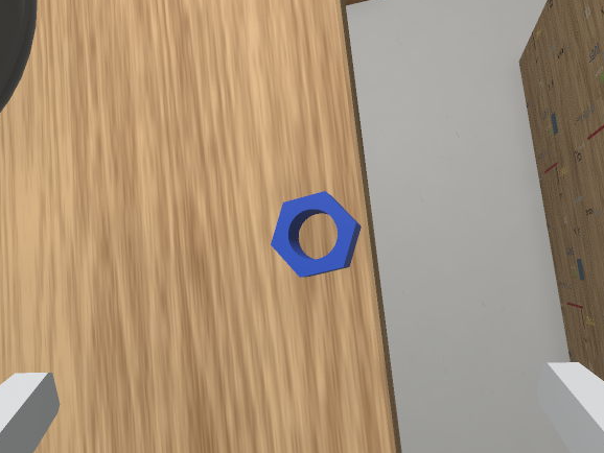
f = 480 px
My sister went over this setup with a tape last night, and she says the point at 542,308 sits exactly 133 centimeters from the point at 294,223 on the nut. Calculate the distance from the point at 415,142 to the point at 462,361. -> 69 centimeters
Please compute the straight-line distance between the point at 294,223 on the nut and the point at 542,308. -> 133 centimeters
